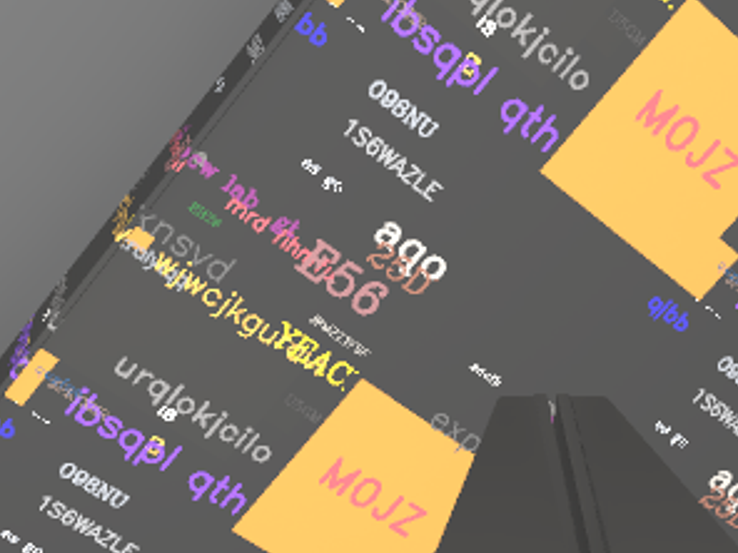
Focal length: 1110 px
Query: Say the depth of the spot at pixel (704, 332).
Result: approx. 17.2cm
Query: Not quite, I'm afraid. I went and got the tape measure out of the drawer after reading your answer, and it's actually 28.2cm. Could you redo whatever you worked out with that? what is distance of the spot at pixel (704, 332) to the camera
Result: 28.2cm
